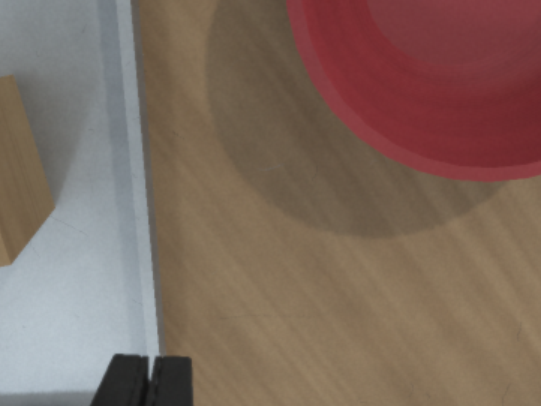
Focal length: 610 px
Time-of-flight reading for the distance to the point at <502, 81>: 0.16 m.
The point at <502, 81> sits 0.16 m from the camera.
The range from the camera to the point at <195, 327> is 0.19 m.
